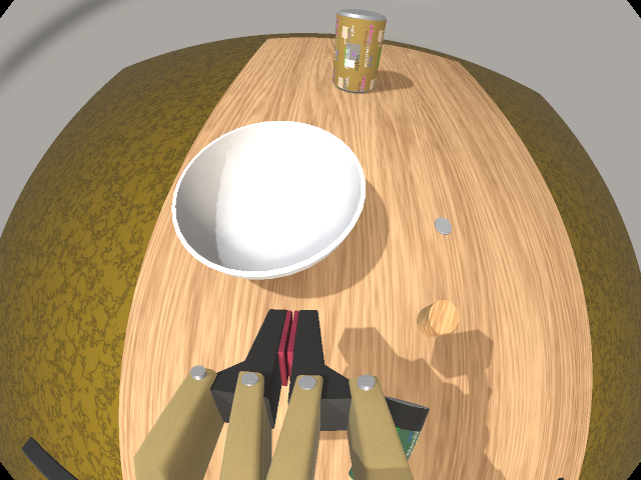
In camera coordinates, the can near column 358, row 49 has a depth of 24.3 centimeters.
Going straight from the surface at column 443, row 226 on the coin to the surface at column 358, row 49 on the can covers 24.5 centimeters.
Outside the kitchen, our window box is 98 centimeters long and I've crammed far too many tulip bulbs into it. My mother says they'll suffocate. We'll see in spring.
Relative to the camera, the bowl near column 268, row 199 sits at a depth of 21 centimeters.
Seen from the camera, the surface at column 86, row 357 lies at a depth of 84.6 centimeters.
